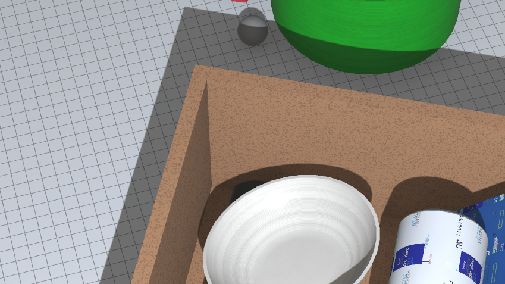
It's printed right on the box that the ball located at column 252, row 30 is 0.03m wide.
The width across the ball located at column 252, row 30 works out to 0.03m.
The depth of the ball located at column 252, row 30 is 1.53m.
